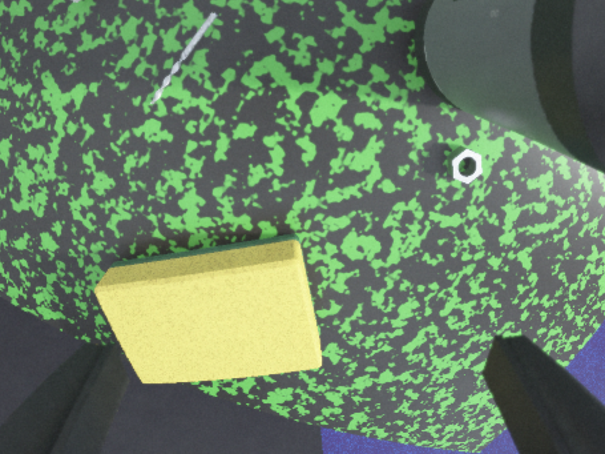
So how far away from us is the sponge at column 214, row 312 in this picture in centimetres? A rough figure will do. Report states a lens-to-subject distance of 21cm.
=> 21cm
